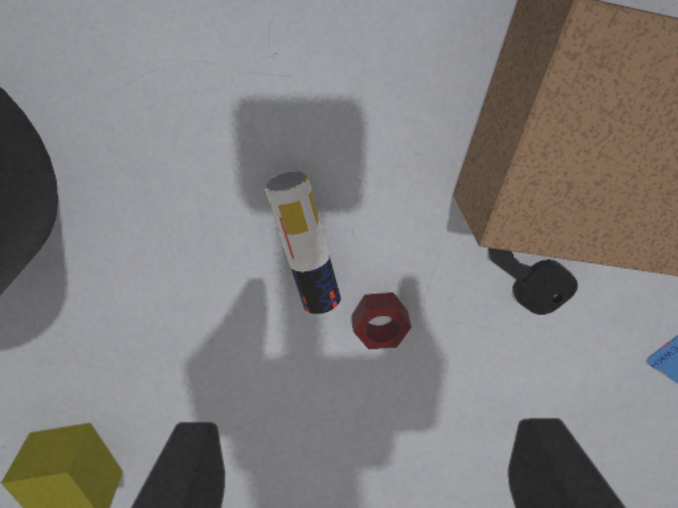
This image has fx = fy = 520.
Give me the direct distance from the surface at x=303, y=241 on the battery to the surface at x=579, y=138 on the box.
8.6 centimetres

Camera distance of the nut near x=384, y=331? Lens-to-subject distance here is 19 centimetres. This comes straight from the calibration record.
19 centimetres

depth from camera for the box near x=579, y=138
12.3 centimetres

